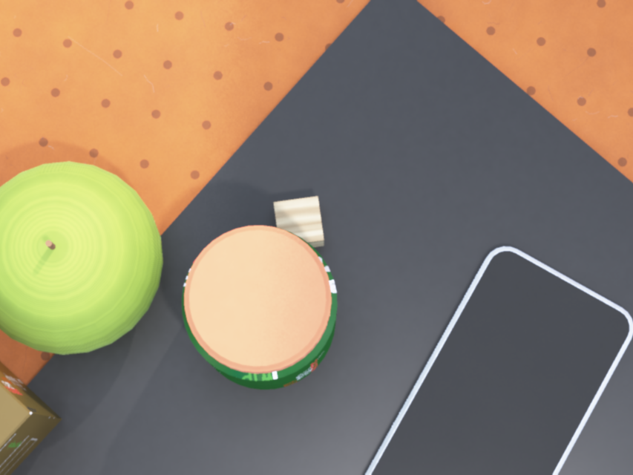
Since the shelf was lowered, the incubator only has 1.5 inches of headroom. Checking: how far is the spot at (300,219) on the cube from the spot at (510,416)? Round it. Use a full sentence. The vector from the spot at (300,219) on the cube to the spot at (510,416) has a length of 5 inches.
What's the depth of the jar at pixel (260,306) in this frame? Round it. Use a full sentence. The camera is separated from the jar at pixel (260,306) by 26 inches.
